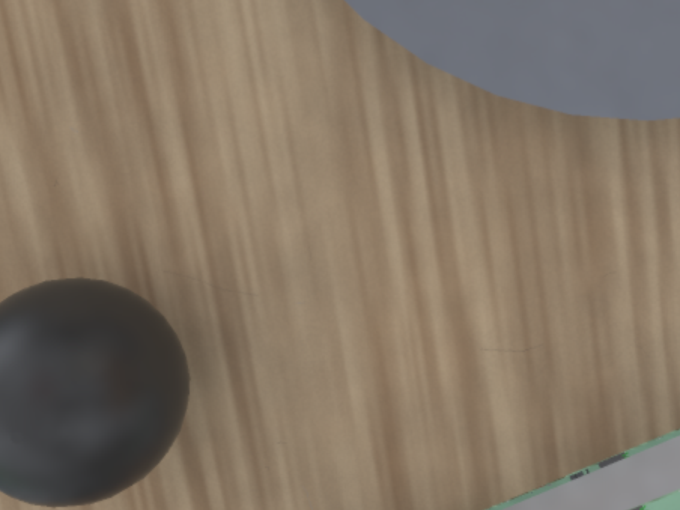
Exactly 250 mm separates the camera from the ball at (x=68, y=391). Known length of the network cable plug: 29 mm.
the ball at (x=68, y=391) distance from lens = 250 mm
